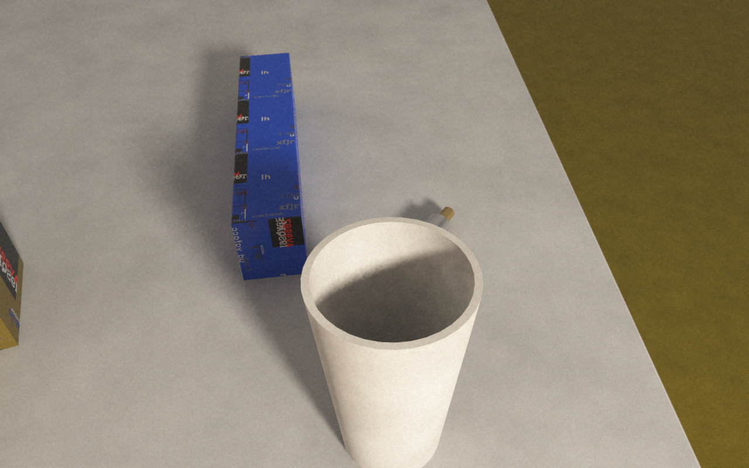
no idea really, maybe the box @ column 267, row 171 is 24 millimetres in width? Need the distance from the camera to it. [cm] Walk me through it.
Real size ≈ 3.9 cm
Edges: (234, 168), (299, 163)
Size in pixels = √((299 - 234)² + (168 - 163)²) = 65 px
Focal length ≈ 630 px
Distance = focal length · real size / size in pixels = 630 · 3.9 / 65 = 37.8 cm
